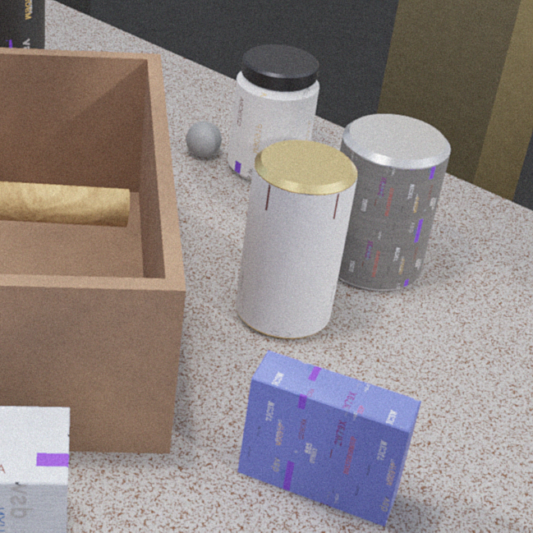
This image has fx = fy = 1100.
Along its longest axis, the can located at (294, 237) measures 5 inches.
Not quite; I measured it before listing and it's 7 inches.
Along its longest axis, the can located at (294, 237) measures 7 inches.
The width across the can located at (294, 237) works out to 3 inches.
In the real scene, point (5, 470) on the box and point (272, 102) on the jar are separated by 23 inches, point to point.
